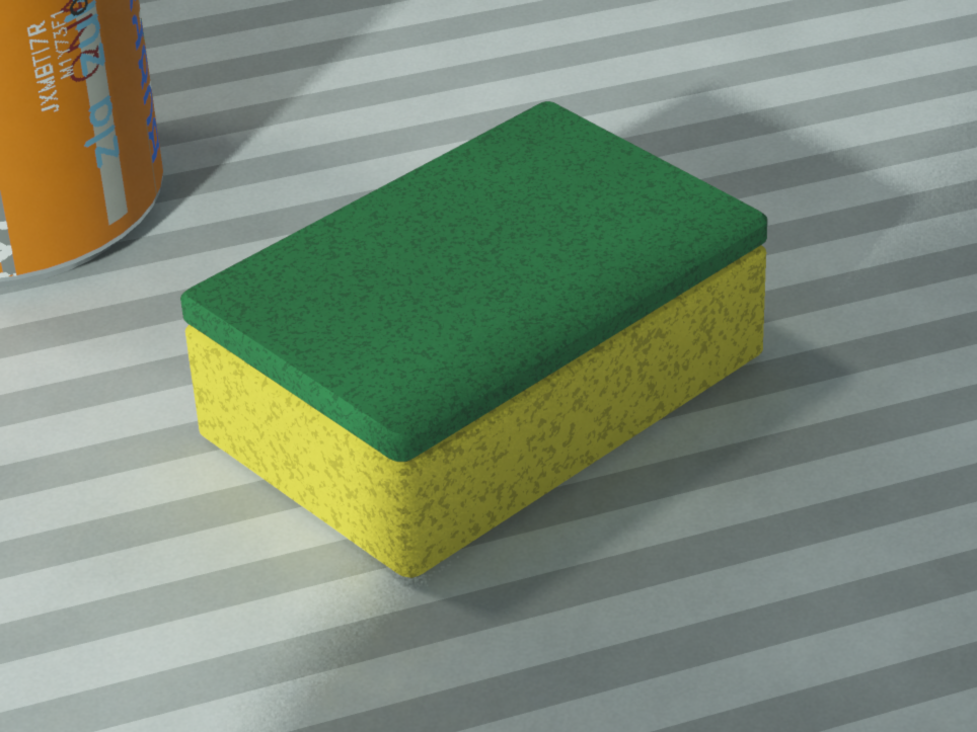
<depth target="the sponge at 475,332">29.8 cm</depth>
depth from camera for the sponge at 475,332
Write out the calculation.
Distance from the camera = 29.8 cm (as stated)
No estimate is needed, so the answer is 29.8 cm.
